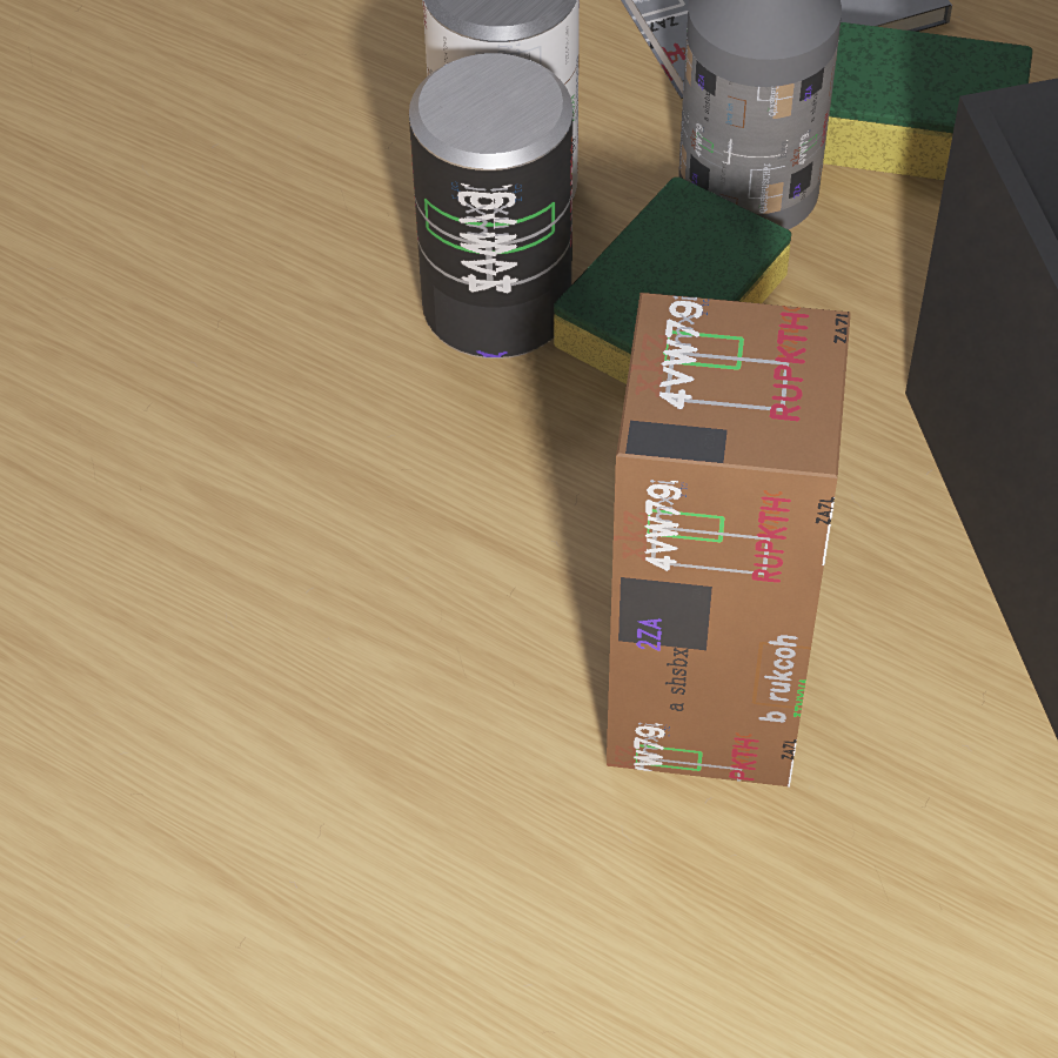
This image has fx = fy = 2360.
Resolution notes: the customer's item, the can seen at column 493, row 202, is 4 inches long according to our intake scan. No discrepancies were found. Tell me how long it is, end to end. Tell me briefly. Based on your figure, 4 inches.
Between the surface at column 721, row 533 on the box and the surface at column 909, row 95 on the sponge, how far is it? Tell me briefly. 11.3 inches
